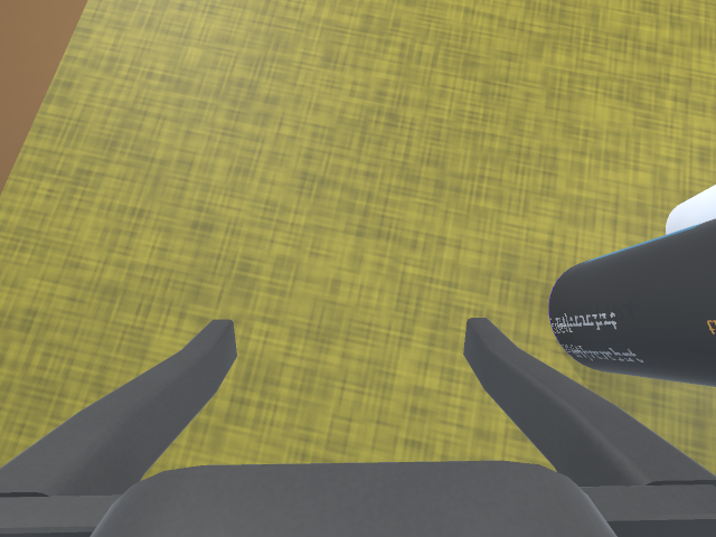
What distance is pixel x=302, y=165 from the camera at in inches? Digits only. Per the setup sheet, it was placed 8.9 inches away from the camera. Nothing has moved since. 8.9
